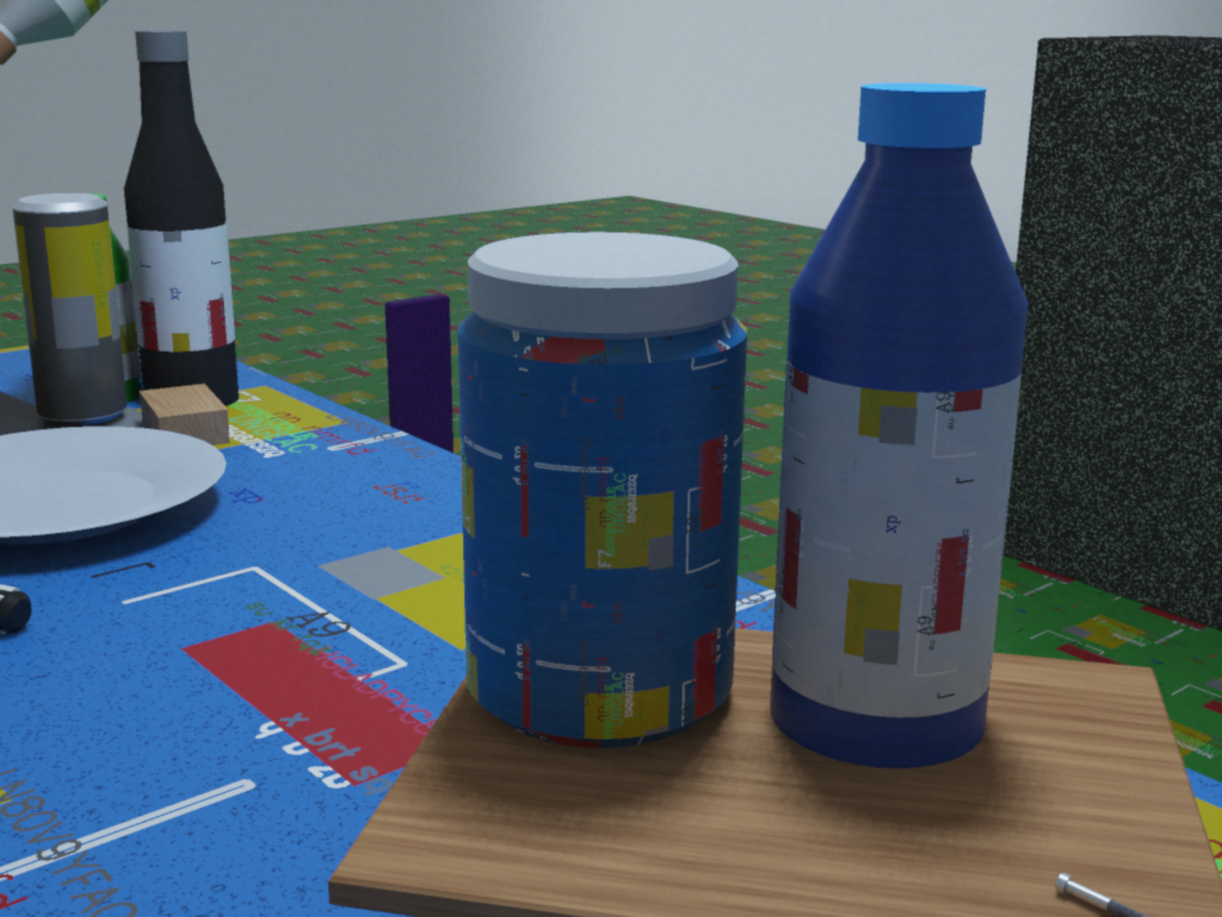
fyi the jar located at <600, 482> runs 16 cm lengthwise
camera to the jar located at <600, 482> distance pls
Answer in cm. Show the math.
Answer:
Real size ≈ 16.0 cm (given)
Opposite edges: (602, 233), (602, 746)
Size in pixels = 746 − 233 = 513 px
Focal length ≈ 1440 px
Depth = focal length × real size / size in pixels = 1440 × 16.0 / 513 = 44.9 cm
